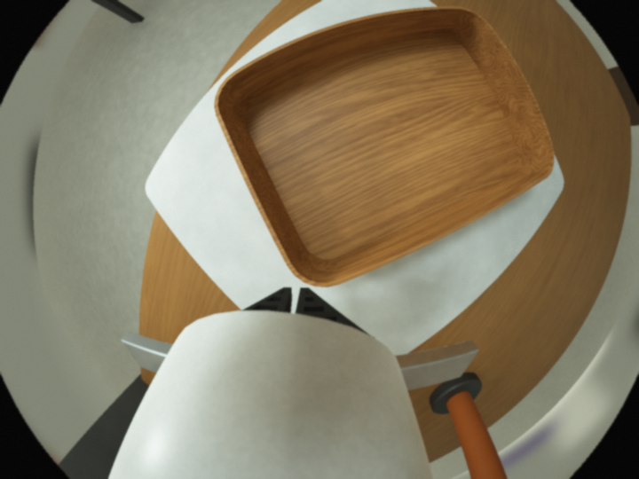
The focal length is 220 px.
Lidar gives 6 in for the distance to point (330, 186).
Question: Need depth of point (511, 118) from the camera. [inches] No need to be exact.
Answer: 4 in

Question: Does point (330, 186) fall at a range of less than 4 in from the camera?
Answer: No

